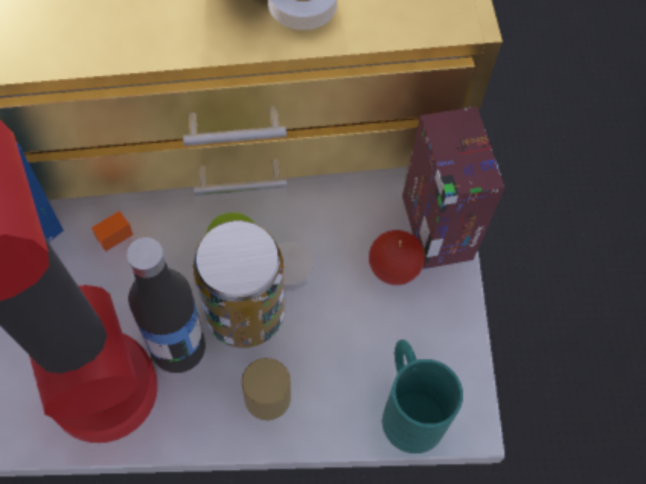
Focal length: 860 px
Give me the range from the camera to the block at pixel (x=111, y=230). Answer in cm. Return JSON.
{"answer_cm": 96}
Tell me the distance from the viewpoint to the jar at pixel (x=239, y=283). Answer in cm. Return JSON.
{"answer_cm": 81}
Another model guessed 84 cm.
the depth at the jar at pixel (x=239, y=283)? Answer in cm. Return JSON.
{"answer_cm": 81}
